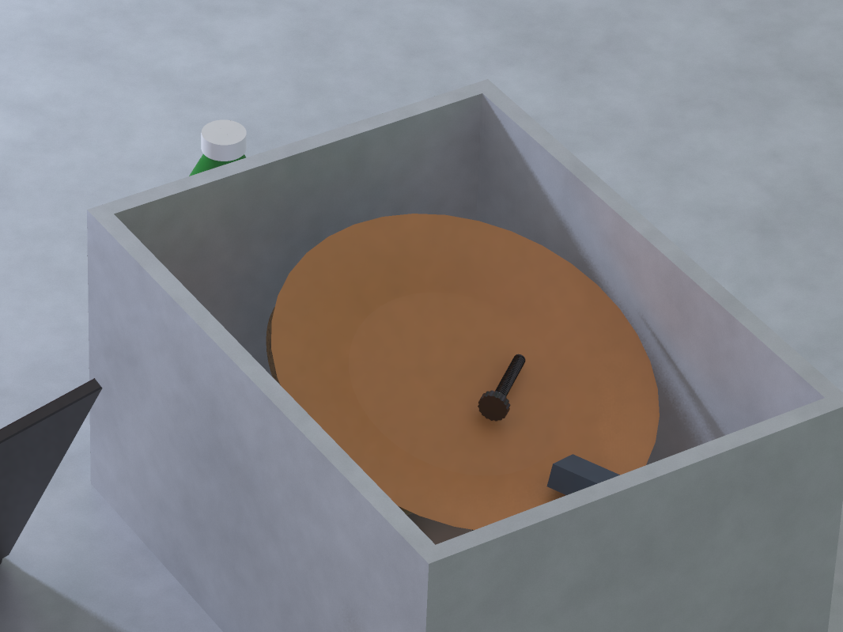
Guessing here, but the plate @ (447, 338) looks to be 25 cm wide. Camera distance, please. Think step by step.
Real size ≈ 20.3 cm
Edge pixels: (338, 232), (560, 459)
Size in the image = √((560 − 338)² + (459 − 232)²) = 318 px
Focal length ≈ 4450 px
Depth = focal length × real size / size in the image = 4450 × 20.3 / 318 = 284.1 cm
